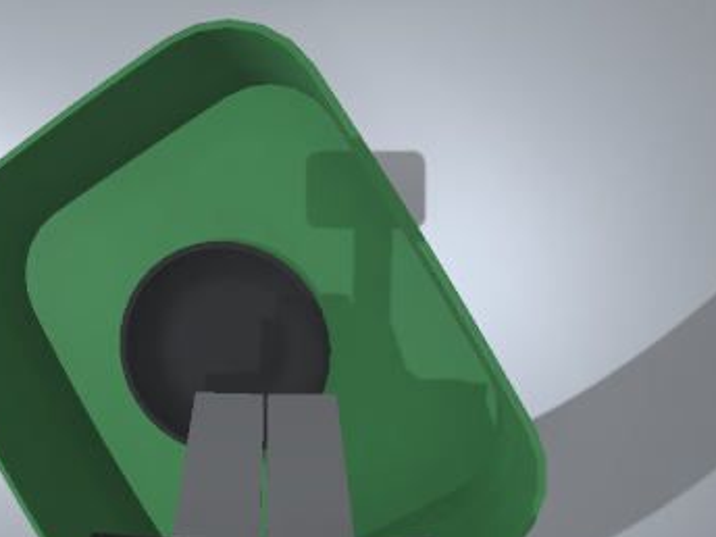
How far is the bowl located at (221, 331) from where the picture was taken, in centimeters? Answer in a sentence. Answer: The depth of the bowl located at (221, 331) is 26.3 cm.
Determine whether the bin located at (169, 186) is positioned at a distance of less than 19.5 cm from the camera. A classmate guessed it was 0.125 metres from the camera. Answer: No
